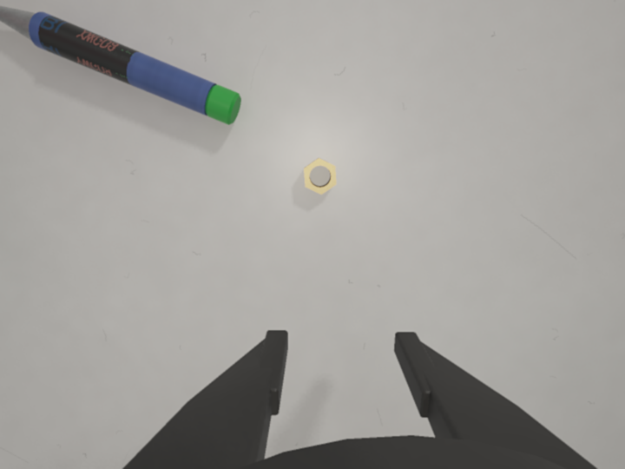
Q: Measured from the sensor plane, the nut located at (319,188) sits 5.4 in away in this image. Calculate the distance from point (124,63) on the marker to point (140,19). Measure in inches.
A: 0.9
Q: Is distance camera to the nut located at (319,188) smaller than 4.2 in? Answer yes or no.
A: No
